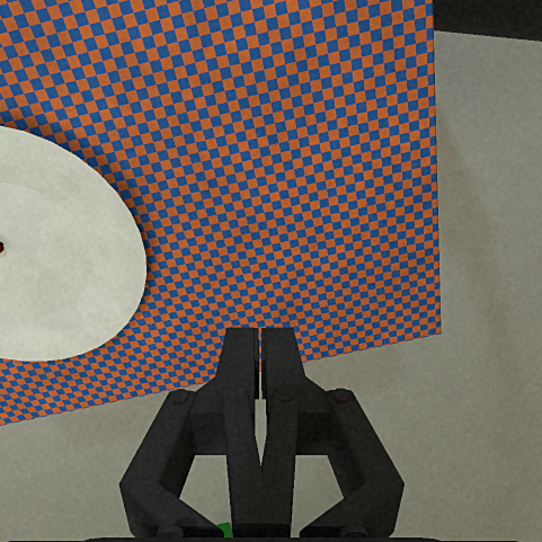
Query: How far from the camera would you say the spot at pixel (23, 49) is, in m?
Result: 0.353
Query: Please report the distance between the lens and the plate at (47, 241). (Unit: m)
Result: 0.438
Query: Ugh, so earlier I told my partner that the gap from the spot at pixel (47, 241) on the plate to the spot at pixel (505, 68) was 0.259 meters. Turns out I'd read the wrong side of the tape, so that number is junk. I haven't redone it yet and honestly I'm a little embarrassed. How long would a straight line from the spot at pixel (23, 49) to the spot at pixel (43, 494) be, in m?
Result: 1.831
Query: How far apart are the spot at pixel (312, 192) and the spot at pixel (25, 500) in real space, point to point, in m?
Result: 1.882
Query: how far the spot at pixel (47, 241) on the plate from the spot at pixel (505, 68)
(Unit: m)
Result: 1.086
